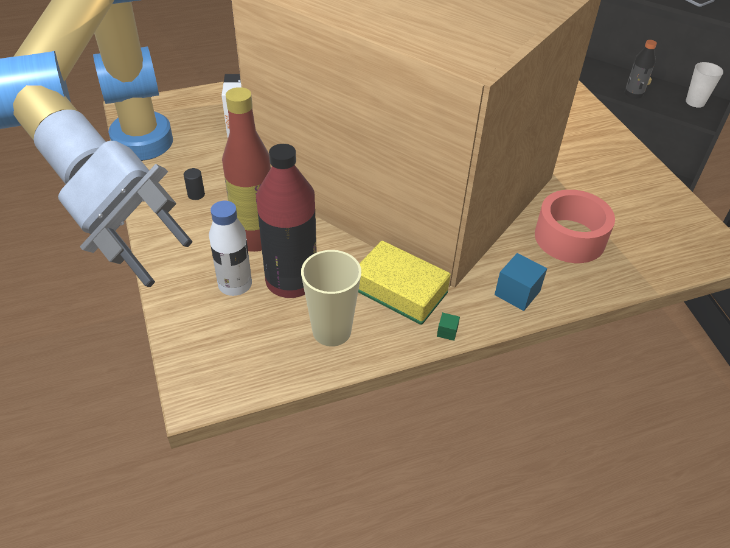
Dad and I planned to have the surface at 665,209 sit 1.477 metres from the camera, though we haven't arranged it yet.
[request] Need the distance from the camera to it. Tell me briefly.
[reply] Along the camera's viewing axis, the surface at 665,209 is 1.072 metres out.
